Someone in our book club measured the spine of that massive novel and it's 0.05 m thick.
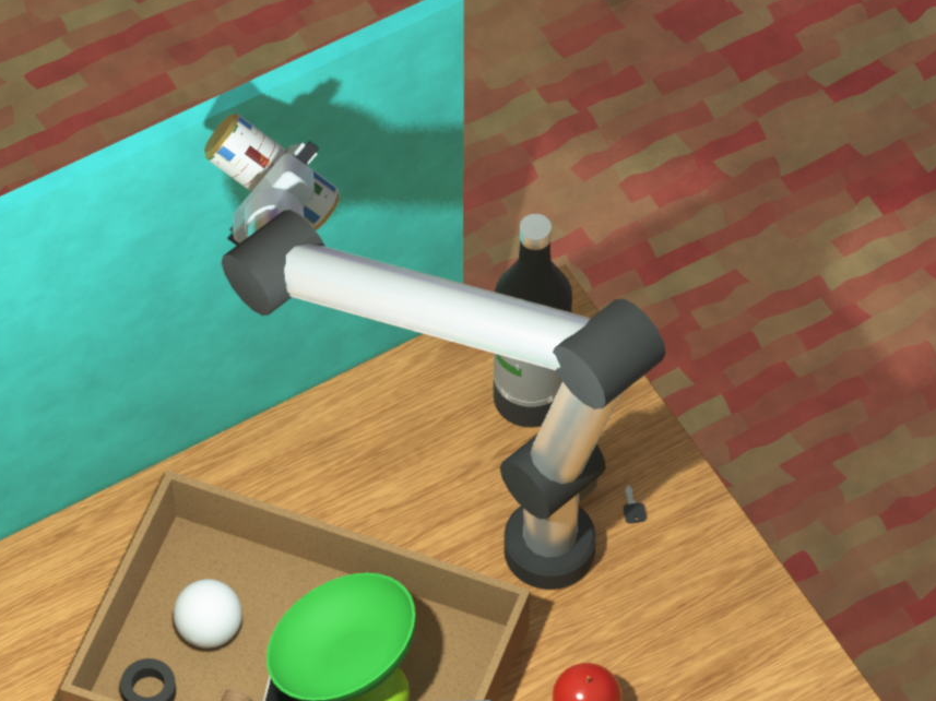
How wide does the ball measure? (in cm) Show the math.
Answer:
Depth ≈ 370.8 cm
Edge pixels: (174, 613), (241, 613)
Apparent span = 241 − 174 = 67 px
Focal length ≈ 3840 px
True span = depth × apparent span / focal length = 370.8 × 67 / 3840 = 6.5 cm
